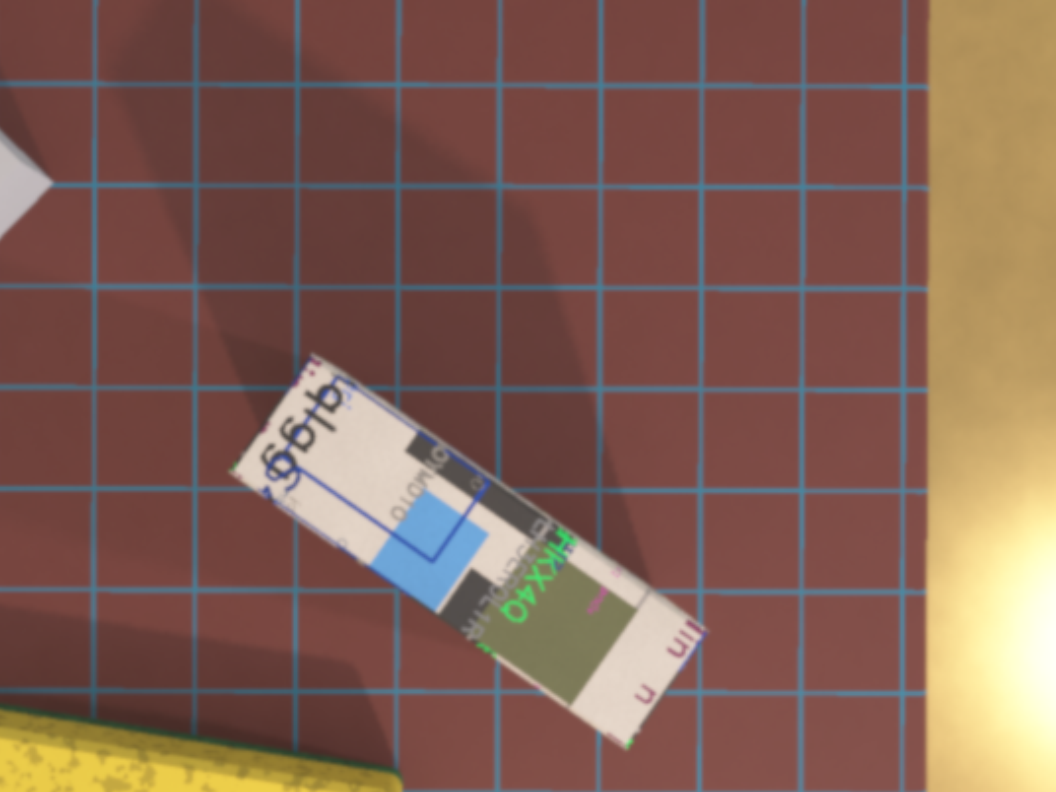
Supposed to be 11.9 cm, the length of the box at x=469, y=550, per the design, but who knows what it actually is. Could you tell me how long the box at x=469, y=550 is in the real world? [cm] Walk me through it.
Distance from the camera: about 27.4 cm
Edges: (272, 412), (668, 689)
Span in the image = sqrt((668 - 272)^2 + (689 - 412)^2) = 483 px
Focal length: about 1460 px
True span = distance from the camera * span in the image / focal length = 27.4 * 483 / 1460 = 9.1 cm
